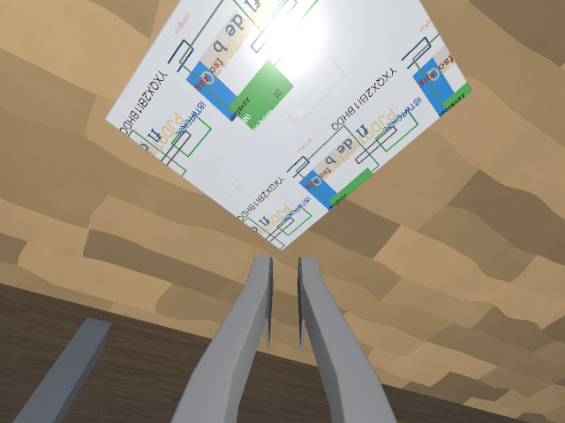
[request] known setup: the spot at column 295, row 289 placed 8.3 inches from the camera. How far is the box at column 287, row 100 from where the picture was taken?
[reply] 4.7 inches
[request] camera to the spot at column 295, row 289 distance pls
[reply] 8.3 inches
